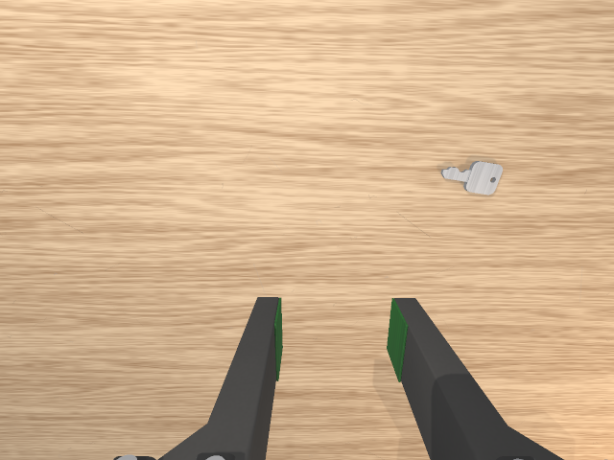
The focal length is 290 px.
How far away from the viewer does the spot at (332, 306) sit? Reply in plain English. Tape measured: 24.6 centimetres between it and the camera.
You said it's 24.6 centimetres.
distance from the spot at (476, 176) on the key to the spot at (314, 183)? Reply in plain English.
11.5 centimetres
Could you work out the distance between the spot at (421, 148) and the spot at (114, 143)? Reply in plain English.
Straight line: 21.2 centimetres.
